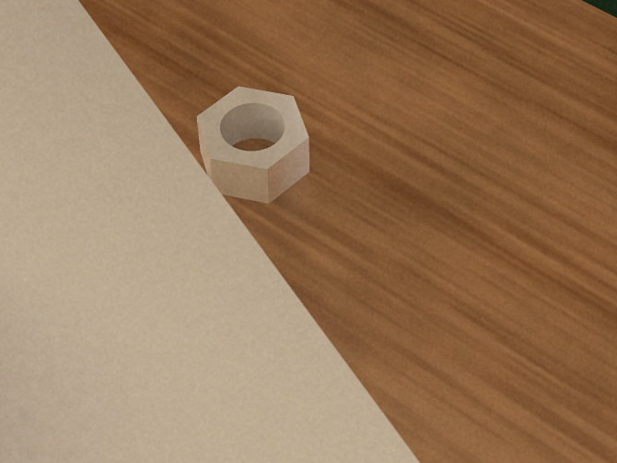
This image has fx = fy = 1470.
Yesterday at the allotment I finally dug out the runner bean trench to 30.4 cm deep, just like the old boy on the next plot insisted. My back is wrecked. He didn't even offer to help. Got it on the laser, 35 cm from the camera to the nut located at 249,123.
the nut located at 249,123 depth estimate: 35 cm
